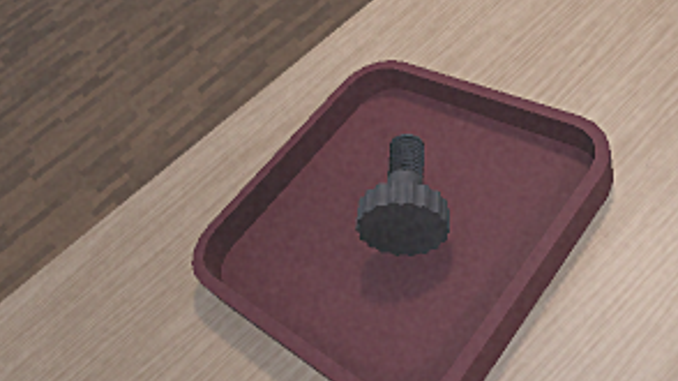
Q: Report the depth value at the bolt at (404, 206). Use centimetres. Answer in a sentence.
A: The distance between the lens and the bolt at (404, 206) is 31.4 cm.
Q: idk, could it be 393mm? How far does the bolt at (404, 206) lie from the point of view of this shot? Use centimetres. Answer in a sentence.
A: Measured from the camera, the bolt at (404, 206) is 31.4 cm away.
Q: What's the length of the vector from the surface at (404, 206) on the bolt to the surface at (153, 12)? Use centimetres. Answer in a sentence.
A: In the real scene, the surface at (404, 206) on the bolt and the surface at (153, 12) are separated by 259.3 cm, point to point.
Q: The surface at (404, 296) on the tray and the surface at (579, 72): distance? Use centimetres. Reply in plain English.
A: Straight-line distance, the surface at (404, 296) on the tray to the surface at (579, 72): 17.7 cm.
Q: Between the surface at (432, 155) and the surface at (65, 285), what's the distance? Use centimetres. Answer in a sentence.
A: Measured point to point, the surface at (432, 155) and the surface at (65, 285) are 25.4 cm apart.
